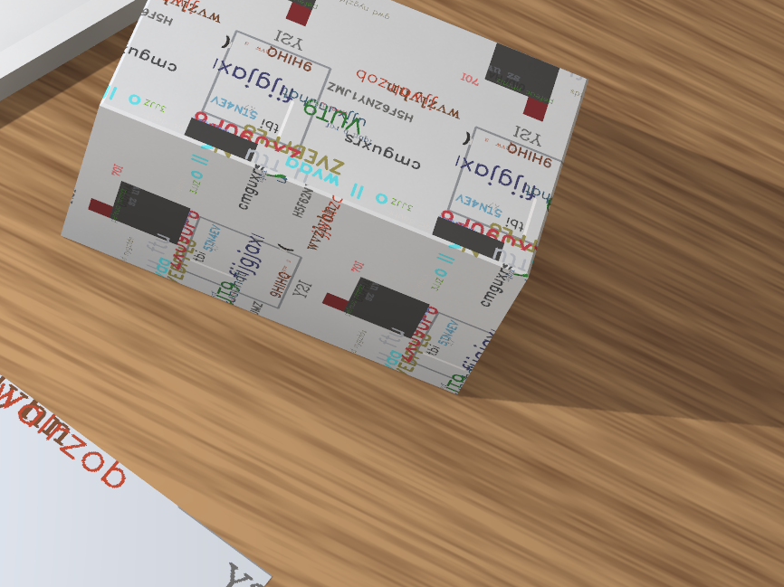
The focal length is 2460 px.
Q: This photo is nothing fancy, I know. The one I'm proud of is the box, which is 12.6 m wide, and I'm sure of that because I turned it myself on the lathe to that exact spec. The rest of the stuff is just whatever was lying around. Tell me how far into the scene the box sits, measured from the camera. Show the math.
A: 12.6 m can't be right, so I'll go by the picture.
True size ≈ 12.6 cm
Opposite edges: (114, 73), (537, 242)
Apparent size = √((537 - 114)² + (242 - 73)²) = 456 px
Depth = focal length · true size / apparent size = 2460 · 12.6 / 456 = 68.0 cm
